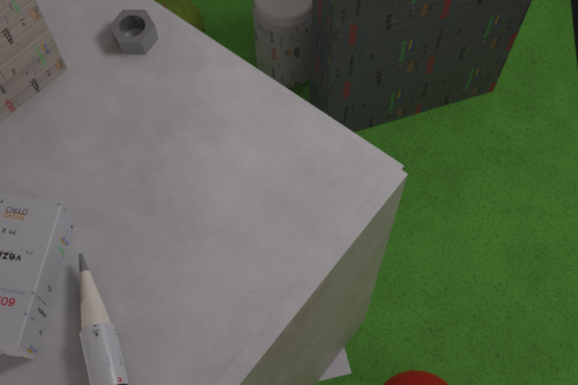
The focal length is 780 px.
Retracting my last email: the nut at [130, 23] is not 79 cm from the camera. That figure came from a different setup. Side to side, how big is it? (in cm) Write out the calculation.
Depth ≈ 50.0 cm
Opposite edges: (116, 42), (152, 21)
Apparent size = √((152 - 116)² + (42 - 21)²) = 42 px
True size = depth × apparent size / focal length = 50.0 × 42 / 780 = 2.7 cm
